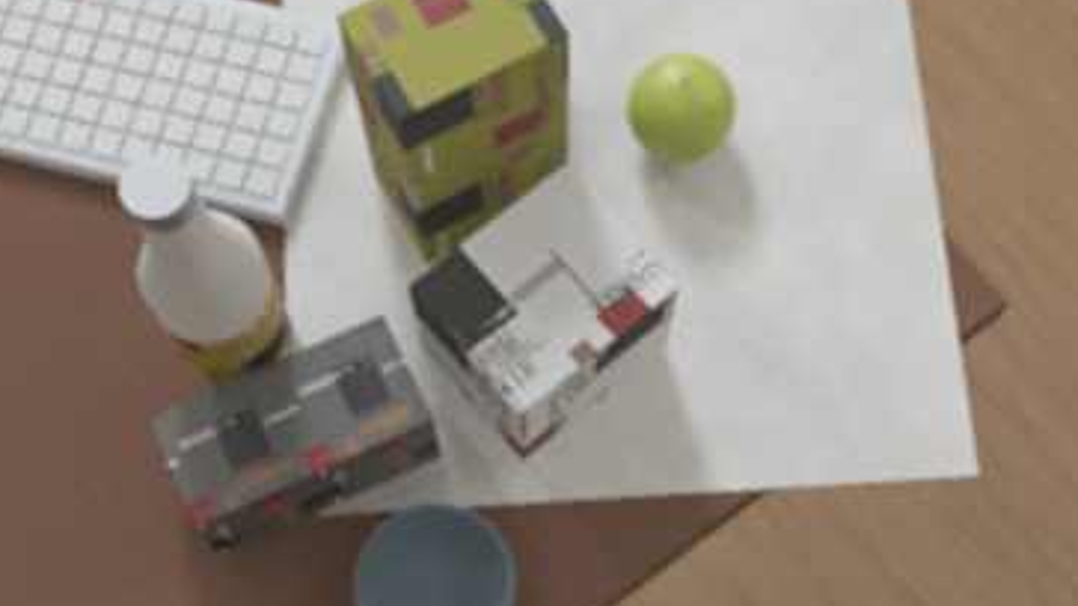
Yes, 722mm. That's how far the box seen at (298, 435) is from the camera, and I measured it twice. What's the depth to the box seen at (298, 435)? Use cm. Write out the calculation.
Depth = 72.2 cm (as stated)
So the depth is 72.2 cm.
